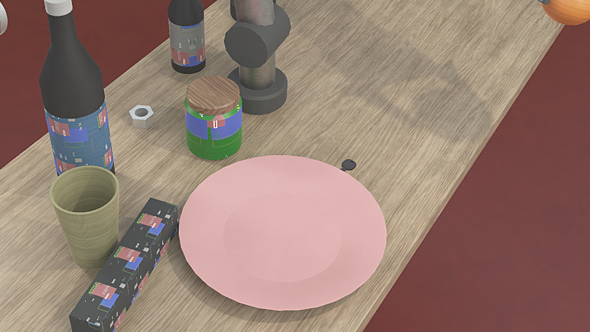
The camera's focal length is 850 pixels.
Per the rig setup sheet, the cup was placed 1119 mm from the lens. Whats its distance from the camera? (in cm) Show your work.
Depth ≈ 111.9 cm (your figure)
There's nothing to calculate: the depth is 111.9 cm.
